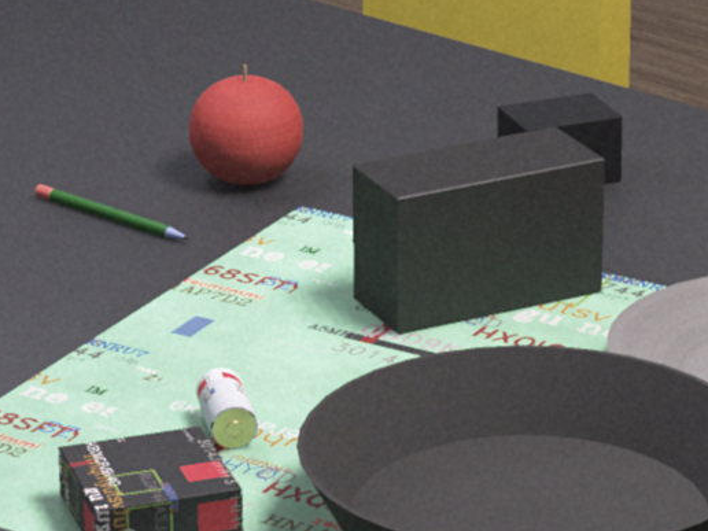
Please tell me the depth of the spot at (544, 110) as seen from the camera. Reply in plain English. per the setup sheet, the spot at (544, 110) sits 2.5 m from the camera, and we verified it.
Based on your figure, 2.5 m.

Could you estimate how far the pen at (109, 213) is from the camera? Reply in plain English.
It's 2.45 m away.

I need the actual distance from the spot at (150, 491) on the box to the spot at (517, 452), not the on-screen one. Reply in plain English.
I get 0.23 m.

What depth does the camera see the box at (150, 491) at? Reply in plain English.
That's 2.02 m.

